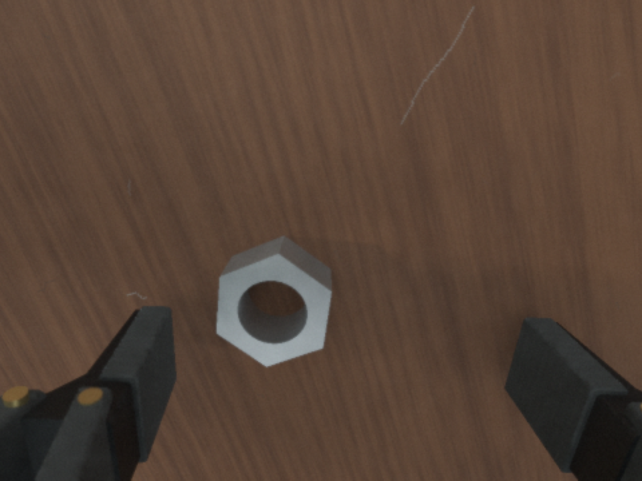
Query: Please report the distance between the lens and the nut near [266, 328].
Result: It's about 134 mm away.
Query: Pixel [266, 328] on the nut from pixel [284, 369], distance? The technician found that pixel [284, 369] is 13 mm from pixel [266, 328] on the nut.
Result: Using the given value, 13 mm.
